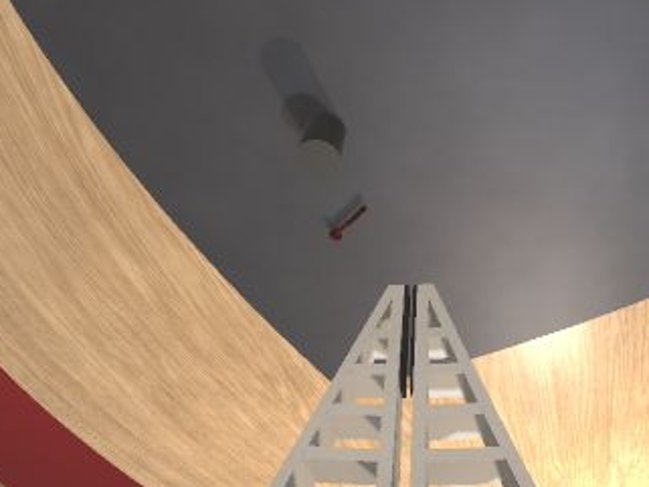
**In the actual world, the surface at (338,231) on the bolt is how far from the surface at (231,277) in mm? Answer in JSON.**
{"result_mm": 86}

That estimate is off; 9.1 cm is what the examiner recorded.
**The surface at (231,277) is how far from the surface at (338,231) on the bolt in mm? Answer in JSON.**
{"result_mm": 91}

